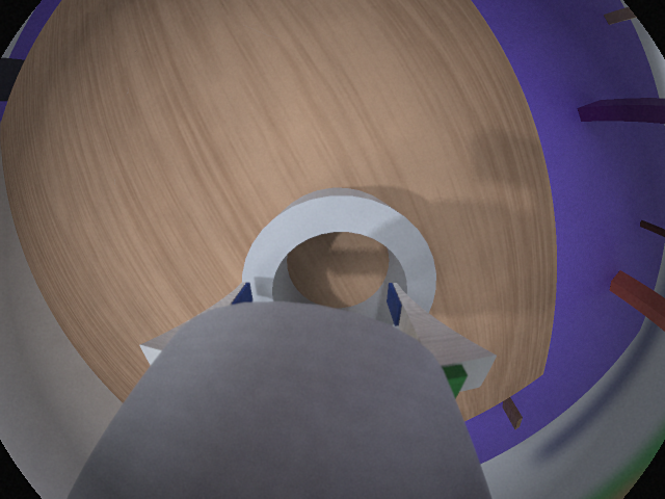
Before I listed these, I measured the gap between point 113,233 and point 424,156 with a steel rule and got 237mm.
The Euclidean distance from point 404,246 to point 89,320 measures 346mm.
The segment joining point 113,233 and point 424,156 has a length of 237mm.
